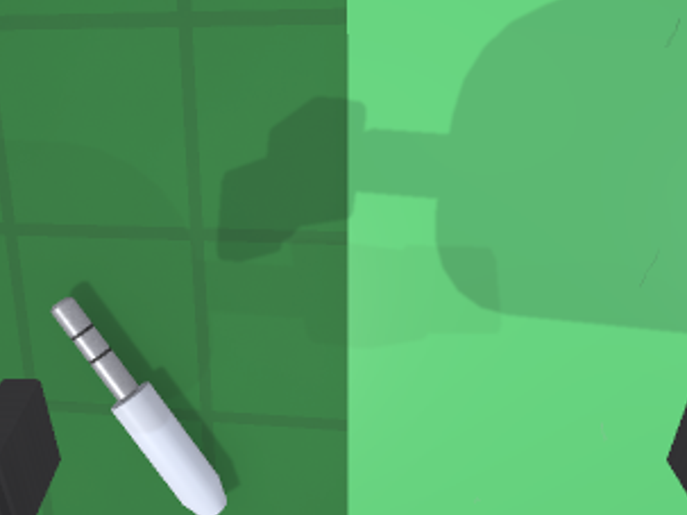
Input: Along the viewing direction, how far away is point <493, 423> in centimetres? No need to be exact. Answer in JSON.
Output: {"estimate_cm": 17}
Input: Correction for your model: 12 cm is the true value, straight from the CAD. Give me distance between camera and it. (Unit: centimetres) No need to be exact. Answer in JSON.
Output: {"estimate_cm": 12}
